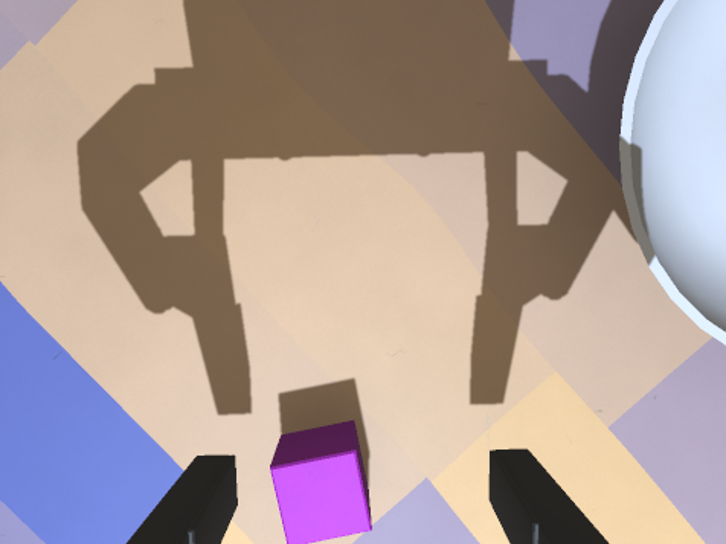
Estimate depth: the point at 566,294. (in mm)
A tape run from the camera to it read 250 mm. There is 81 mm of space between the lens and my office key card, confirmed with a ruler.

250 mm

